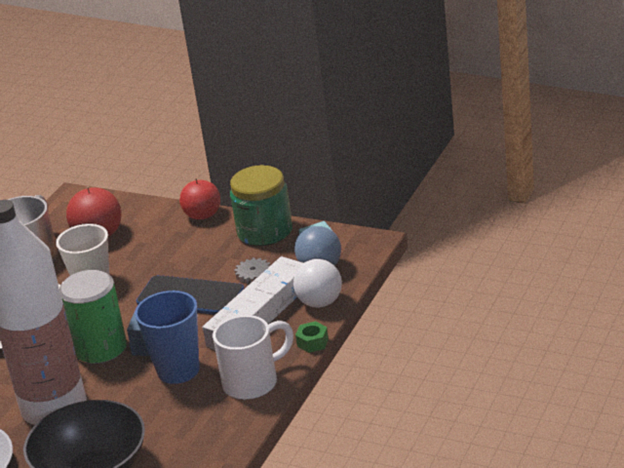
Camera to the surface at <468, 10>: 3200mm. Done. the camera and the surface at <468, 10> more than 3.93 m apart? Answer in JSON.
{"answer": false}
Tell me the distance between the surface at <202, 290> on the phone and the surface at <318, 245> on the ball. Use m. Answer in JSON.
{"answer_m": 0.13}
